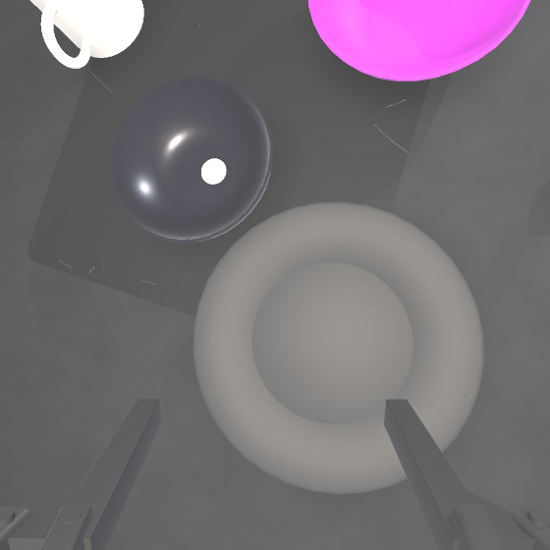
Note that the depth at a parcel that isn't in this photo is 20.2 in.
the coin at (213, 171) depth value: 15.7 in.
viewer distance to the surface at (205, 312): 14.7 in.
